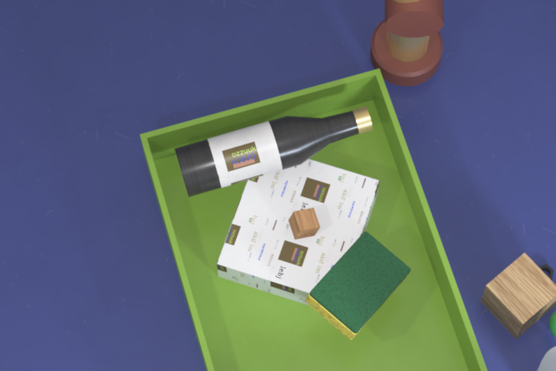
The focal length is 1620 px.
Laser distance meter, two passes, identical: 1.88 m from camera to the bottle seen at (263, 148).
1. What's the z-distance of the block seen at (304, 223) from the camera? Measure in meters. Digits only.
1.87
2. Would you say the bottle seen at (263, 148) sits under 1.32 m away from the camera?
Nope
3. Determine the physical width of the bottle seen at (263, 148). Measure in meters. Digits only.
0.06
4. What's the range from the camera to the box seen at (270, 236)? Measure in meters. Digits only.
1.9
